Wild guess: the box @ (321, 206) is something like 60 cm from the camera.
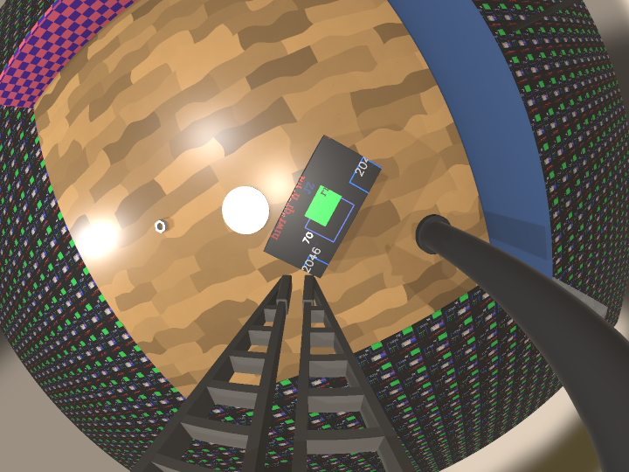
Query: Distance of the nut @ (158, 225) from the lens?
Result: About 49.6 cm.
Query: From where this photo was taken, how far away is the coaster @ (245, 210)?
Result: Roughly 50.4 cm from the viewpoint.
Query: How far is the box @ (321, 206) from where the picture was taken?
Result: That's 43.2 cm.
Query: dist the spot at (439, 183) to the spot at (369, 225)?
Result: 19.1 cm
